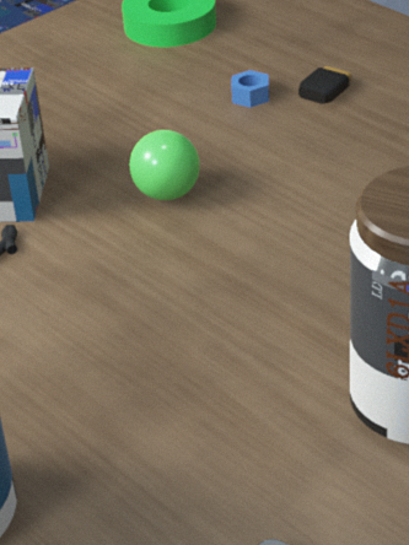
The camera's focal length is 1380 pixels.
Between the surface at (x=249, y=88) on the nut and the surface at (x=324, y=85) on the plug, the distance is 5 centimetres.
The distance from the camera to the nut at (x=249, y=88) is 96 centimetres.
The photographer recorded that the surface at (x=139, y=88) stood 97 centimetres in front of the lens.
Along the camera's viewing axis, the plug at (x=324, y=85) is 94 centimetres out.
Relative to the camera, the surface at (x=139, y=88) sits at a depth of 97 centimetres.
